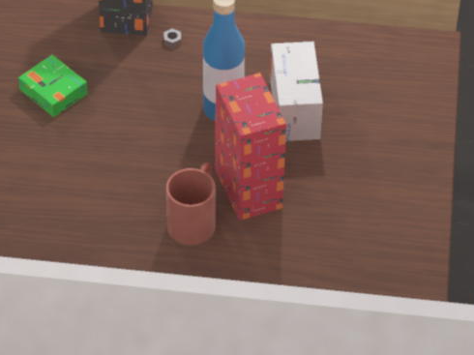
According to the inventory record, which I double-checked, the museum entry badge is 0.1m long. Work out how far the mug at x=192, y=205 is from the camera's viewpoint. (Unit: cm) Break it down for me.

Real size ≈ 10.6 cm
Opposite edges: (191, 168), (191, 244)
Apparent size = 244 - 168 = 76 px
Focal length ≈ 1840 px
Depth = focal length × real size / apparent size = 1840 × 10.6 / 76 = 256.6 cm
